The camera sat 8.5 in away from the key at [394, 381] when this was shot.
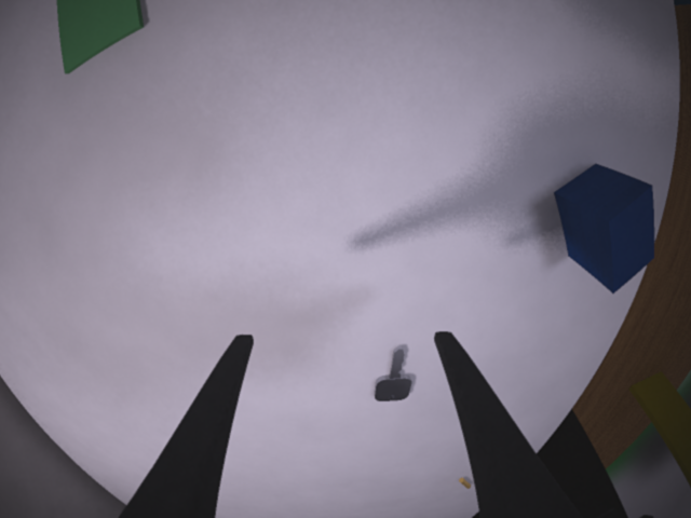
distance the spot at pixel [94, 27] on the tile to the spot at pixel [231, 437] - 13.7 in
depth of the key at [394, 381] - 8.5 in
